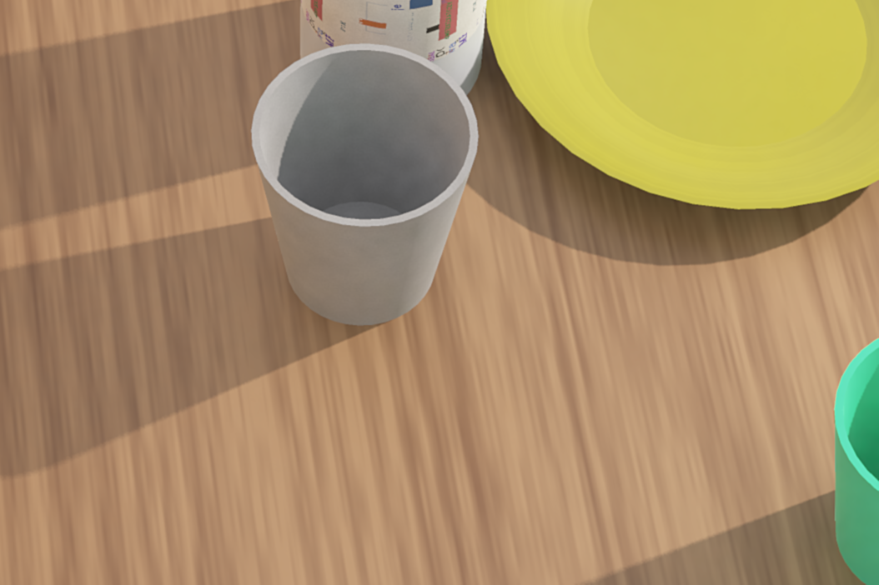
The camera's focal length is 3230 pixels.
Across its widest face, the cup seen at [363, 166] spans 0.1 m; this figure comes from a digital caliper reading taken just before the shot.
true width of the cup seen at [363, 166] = 0.1 m
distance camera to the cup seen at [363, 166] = 1.6 m
